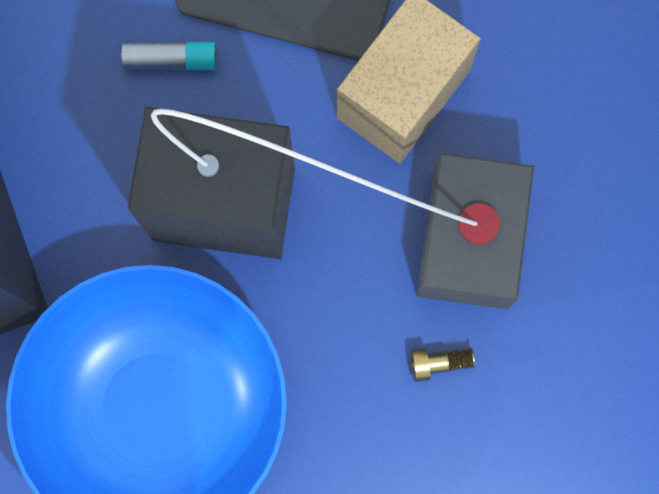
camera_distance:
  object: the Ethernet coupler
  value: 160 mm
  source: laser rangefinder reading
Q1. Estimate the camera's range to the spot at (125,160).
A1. Its depth is about 1067 mm.

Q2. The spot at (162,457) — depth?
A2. About 1027 mm from the camera.

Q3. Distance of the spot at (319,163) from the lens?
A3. I'd say 848 mm.

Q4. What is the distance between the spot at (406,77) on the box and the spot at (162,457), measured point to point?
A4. Close to 327 mm.

